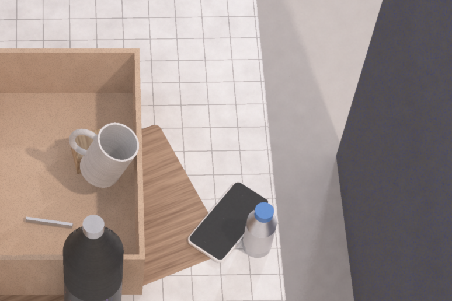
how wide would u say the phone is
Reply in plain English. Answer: Maybe 0.07 meters.
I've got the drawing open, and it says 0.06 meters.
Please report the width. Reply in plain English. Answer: 0.06 meters
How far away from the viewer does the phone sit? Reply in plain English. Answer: The camera is 2.02 meters from the phone.
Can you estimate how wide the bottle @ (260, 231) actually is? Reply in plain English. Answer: 0.04 meters
